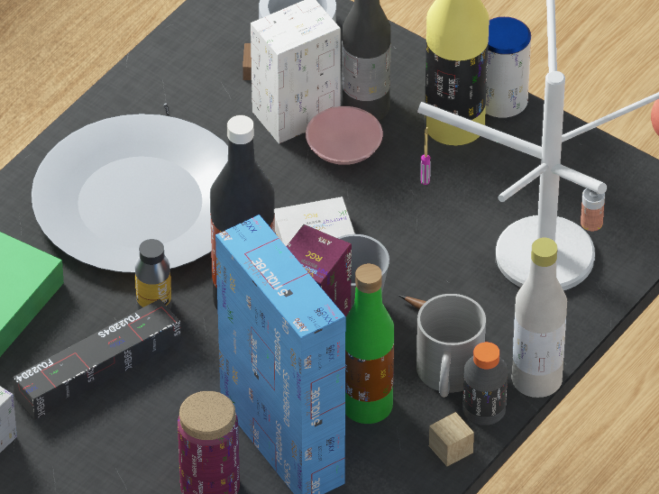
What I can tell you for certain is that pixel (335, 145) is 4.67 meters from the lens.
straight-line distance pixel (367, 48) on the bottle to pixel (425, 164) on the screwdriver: 0.18 meters.
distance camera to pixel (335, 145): 4.67 meters.
